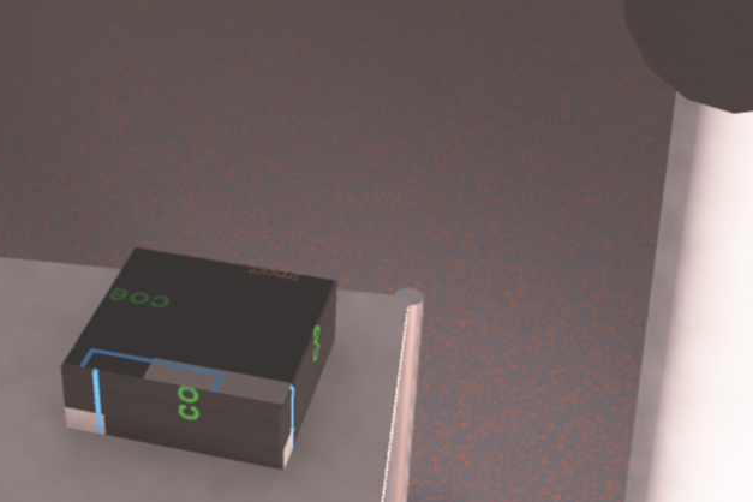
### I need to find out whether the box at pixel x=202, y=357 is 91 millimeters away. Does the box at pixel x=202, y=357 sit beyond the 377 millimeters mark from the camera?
yes

